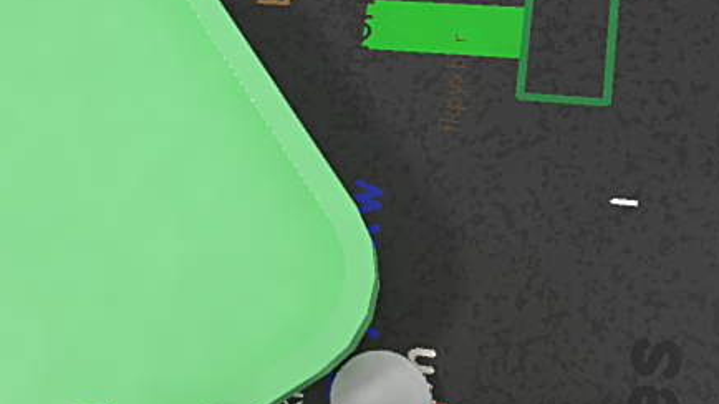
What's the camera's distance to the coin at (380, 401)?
144 millimetres, roughly.
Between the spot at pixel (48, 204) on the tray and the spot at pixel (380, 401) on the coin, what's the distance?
Straight line: 83 millimetres.
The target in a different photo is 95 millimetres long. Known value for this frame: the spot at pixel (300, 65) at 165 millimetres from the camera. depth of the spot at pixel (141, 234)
156 millimetres.
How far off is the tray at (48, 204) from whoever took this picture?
The camera is 159 millimetres from the tray at (48, 204).
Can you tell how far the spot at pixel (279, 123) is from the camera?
149 millimetres.
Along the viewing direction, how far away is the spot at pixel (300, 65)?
165 millimetres, going by the figure you gave.
